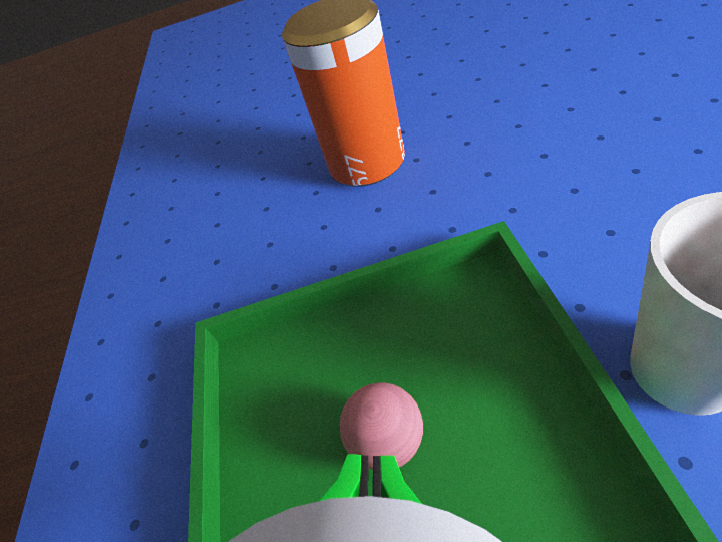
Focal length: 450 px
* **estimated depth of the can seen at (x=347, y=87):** 30.2cm
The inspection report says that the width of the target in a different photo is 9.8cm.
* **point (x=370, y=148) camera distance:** 33.9cm
